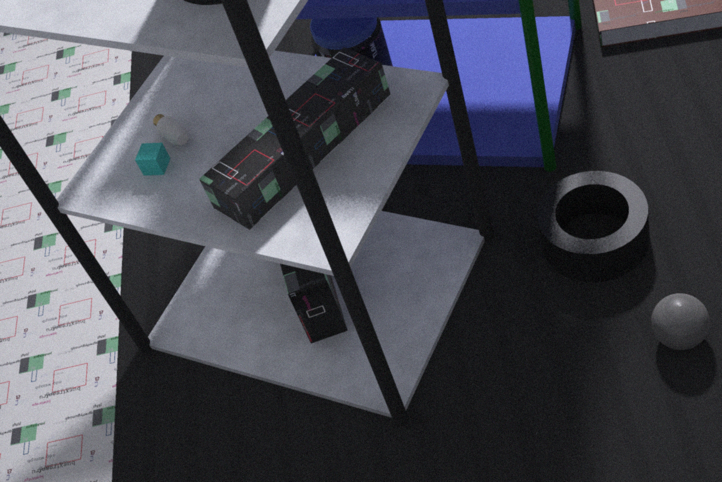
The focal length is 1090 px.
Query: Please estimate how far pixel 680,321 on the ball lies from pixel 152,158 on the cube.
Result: 52.1 cm
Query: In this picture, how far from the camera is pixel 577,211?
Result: 120 cm
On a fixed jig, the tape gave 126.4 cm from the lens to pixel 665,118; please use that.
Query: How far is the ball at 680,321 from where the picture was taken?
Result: 103 cm
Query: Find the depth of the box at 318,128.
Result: 97.8 cm
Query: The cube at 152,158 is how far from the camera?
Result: 102.3 cm
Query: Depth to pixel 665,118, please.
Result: 126.4 cm
